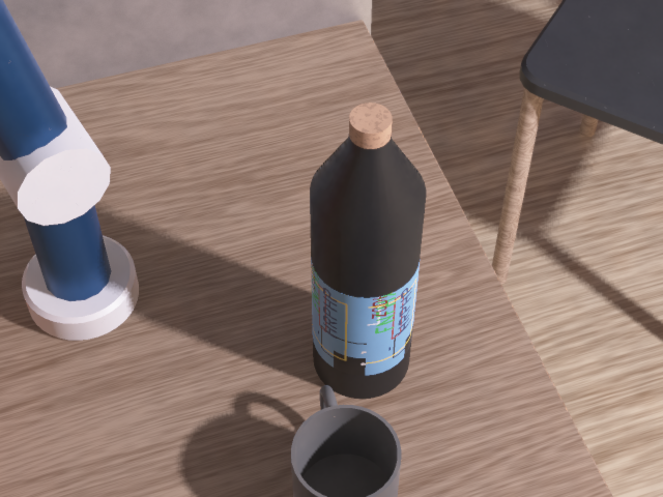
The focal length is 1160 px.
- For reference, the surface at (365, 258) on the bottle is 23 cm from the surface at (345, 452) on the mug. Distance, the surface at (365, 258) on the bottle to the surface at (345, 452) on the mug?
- 23 cm
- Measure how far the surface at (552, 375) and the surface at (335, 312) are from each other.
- roughly 101 cm
